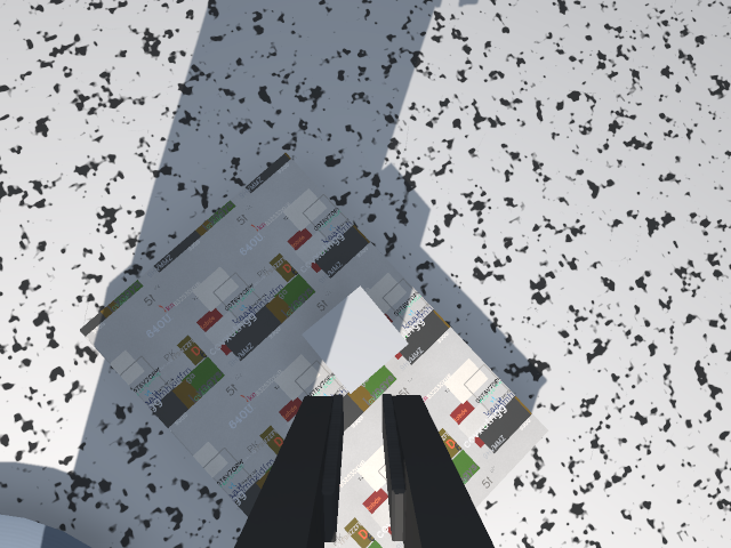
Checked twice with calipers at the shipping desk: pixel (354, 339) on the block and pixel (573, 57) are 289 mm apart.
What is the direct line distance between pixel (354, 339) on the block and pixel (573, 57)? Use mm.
Based on your figure, 289 mm.
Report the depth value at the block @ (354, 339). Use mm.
237 mm from the camera.
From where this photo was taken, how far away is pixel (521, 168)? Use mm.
The camera is 323 mm from pixel (521, 168).
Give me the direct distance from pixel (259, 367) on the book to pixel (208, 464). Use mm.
I get 67 mm.
